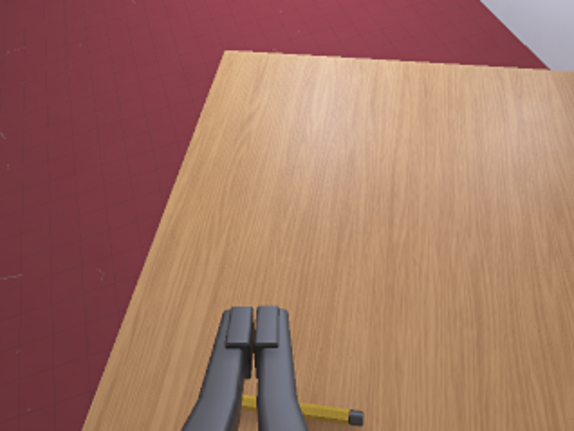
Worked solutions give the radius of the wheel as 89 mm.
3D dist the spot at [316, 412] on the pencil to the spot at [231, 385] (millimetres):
218
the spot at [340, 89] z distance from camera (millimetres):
452
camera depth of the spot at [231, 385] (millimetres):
101
